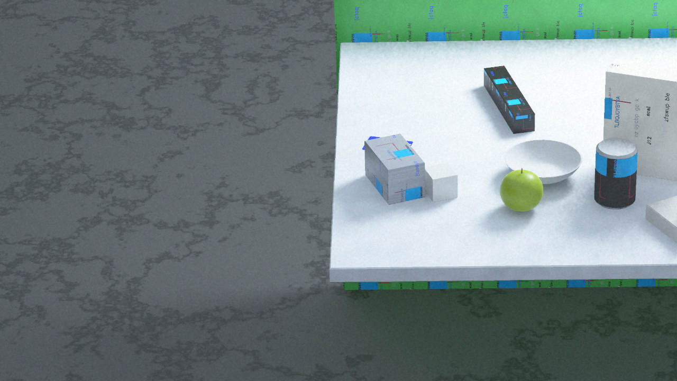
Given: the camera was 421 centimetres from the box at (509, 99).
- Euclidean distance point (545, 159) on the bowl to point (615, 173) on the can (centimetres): 22
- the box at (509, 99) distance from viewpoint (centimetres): 421
